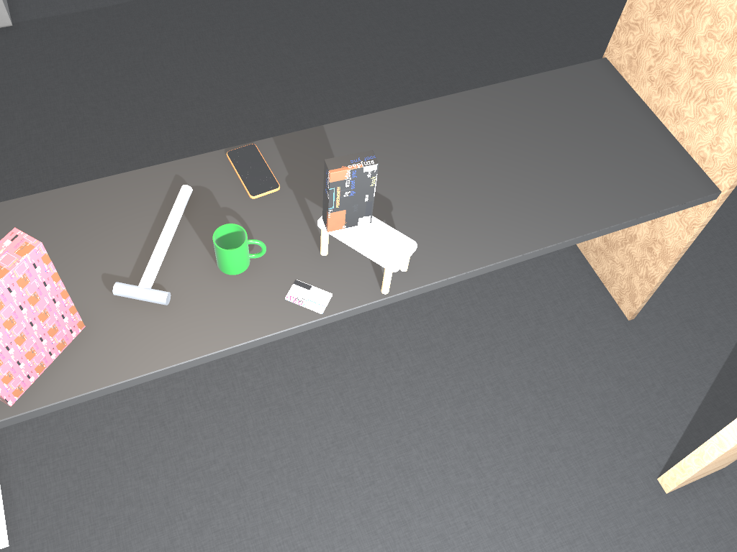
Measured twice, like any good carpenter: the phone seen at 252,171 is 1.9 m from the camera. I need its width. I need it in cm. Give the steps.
Depth ≈ 190.0 cm (from the question)
Edges: (239, 178), (266, 163)
Apparent size = sqrt((266 - 239)^2 + (178 - 163)^2) = 31 px
Focal length ≈ 710 px
Actual size = depth * apparent size / focal length = 190.0 * 31 / 710 = 8.3 cm
